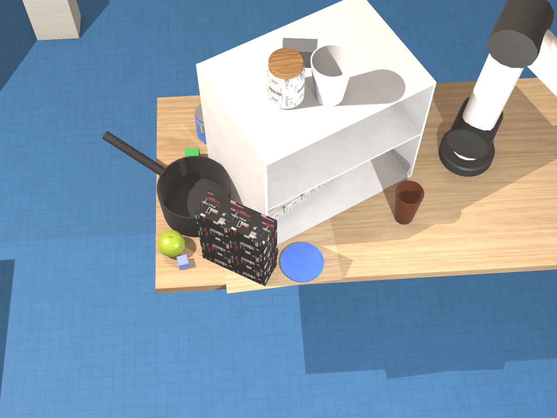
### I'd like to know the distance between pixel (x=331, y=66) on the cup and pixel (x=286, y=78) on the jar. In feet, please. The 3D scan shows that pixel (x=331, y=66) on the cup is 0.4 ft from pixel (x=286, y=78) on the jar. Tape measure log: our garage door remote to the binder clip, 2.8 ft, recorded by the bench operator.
0.4 ft

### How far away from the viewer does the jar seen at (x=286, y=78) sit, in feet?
5 ft

